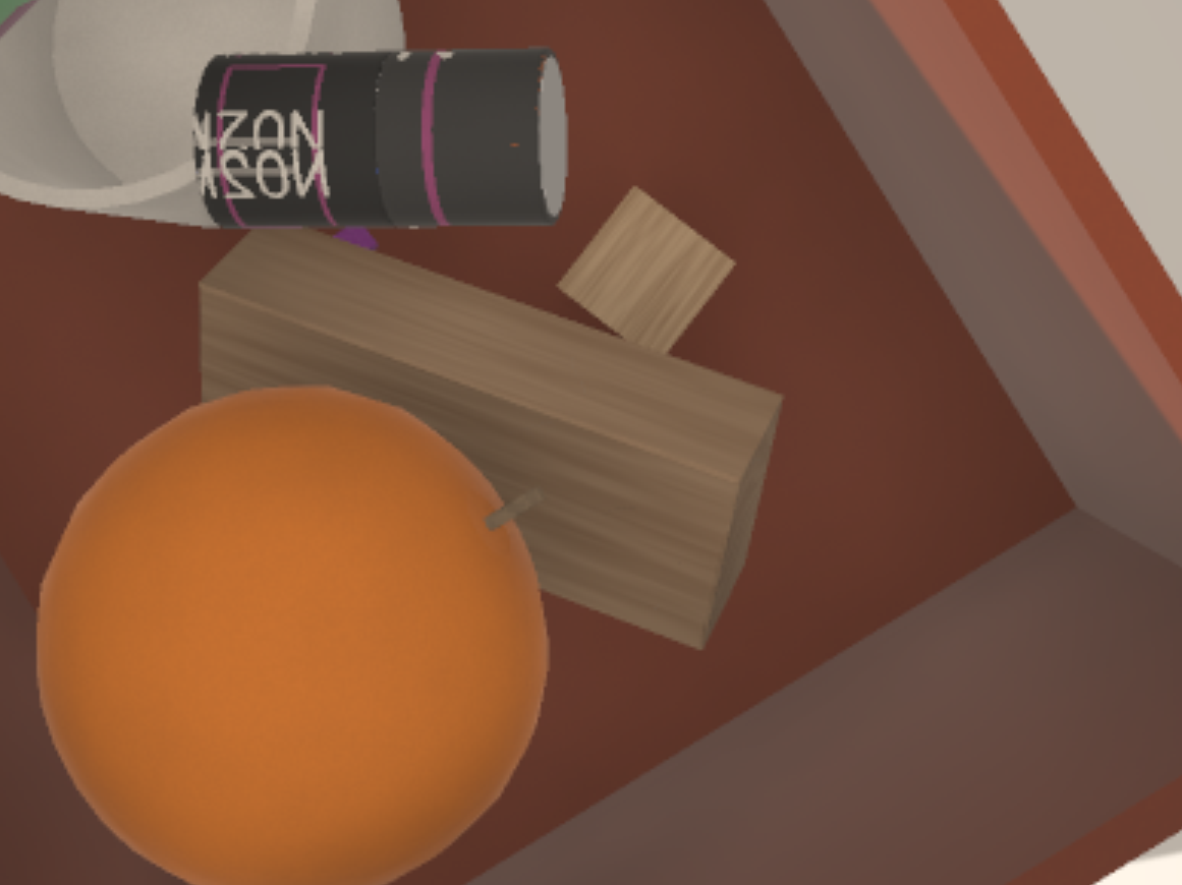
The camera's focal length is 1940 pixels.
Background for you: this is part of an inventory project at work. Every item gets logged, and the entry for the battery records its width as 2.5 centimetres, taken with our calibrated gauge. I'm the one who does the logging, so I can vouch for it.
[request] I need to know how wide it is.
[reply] 2.5 centimetres
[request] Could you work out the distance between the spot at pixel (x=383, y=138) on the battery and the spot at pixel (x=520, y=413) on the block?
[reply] 7.4 centimetres
